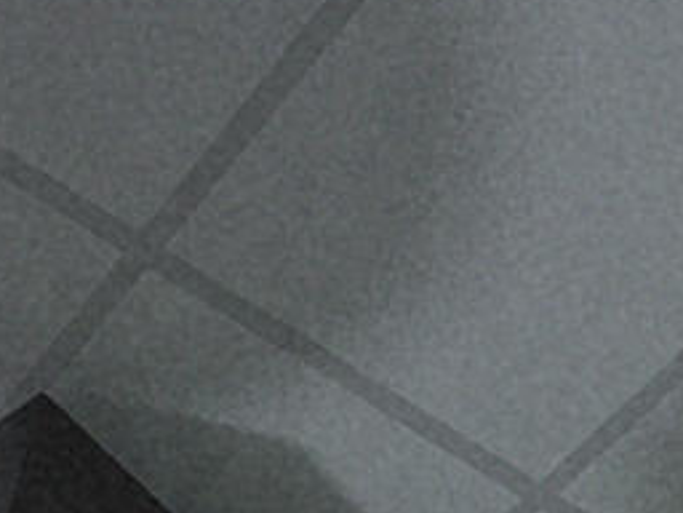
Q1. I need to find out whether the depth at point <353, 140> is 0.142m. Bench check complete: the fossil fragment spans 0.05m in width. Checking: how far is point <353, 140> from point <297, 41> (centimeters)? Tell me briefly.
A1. Just about 1.2 cm.

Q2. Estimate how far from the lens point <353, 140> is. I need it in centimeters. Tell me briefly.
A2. It's roughly 12.1 cm from the lens.

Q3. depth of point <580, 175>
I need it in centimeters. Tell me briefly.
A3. Point <580, 175> sits about 12.4 cm away.

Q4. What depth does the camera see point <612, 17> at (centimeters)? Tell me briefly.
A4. Depth: 11.6 cm.

